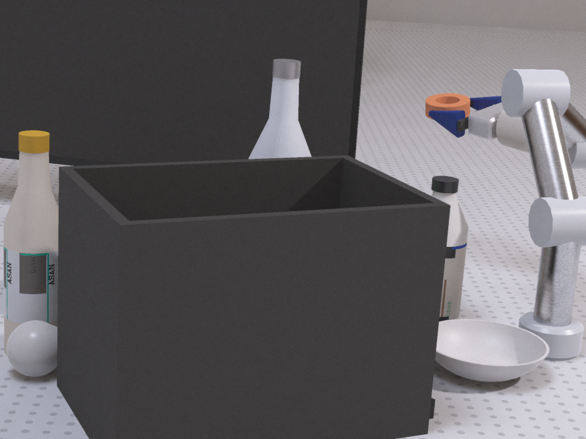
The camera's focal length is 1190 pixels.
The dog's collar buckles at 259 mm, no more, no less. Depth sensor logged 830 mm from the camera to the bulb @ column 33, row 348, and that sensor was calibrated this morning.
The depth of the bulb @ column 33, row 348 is 830 mm.
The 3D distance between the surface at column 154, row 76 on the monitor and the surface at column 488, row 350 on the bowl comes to 463 mm.
